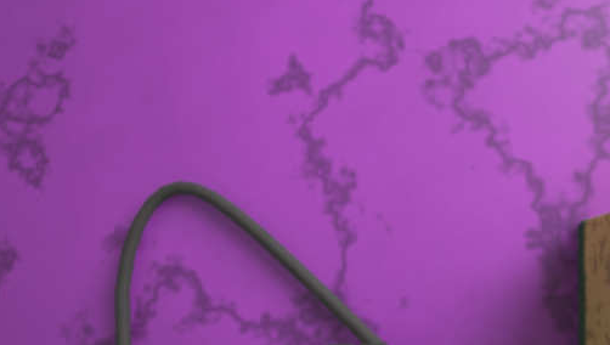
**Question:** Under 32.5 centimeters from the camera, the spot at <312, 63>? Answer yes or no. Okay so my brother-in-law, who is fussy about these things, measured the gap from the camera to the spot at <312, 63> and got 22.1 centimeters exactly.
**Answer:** Yes

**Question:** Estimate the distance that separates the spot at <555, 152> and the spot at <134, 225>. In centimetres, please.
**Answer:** 19.5 centimeters

